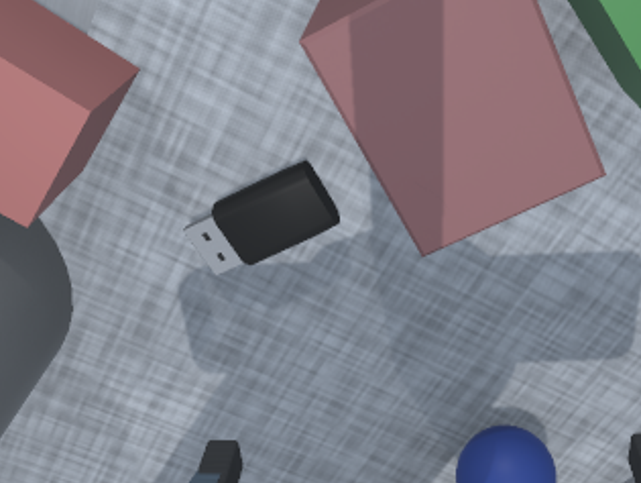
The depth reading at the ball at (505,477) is 185 millimetres.
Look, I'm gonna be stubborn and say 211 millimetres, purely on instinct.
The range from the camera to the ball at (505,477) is 185 millimetres.
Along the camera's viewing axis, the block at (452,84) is 119 millimetres out.
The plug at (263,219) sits 173 millimetres from the camera.
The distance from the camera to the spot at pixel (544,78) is 117 millimetres.
